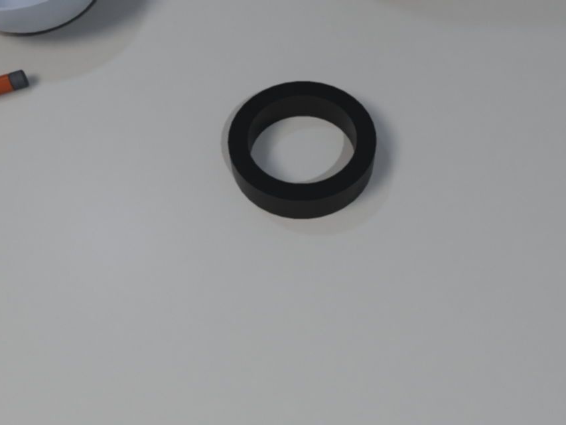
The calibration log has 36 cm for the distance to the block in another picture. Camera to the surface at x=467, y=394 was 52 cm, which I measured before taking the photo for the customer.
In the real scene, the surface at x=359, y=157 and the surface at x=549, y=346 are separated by 22.8 cm, point to point.
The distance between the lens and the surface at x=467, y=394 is 52 cm.
